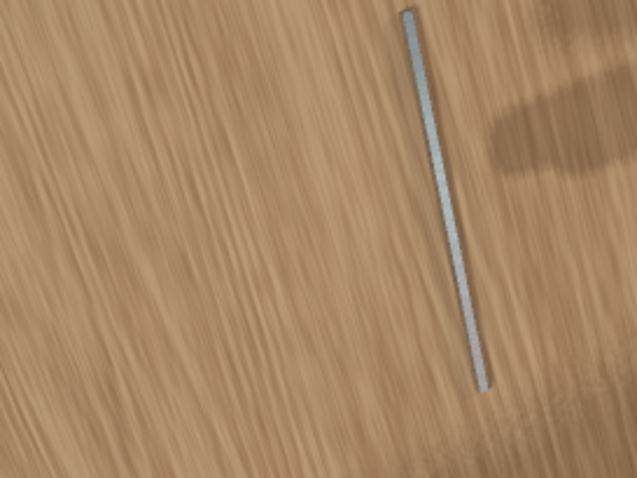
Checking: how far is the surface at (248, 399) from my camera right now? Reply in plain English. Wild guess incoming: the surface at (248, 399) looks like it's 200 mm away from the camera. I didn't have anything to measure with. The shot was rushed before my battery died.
Looks like 219 mm.
